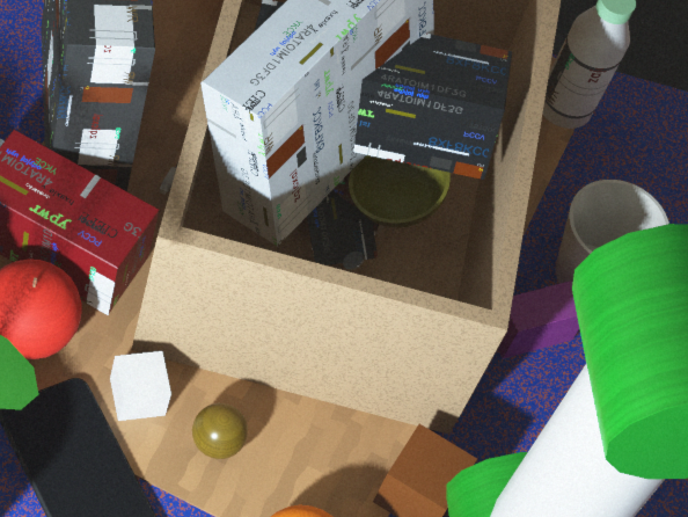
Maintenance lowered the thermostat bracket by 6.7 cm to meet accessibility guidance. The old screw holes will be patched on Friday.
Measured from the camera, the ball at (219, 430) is 149 cm away.
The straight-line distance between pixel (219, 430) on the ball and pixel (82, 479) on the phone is 11 cm.
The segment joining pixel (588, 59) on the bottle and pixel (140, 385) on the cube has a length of 48 cm.
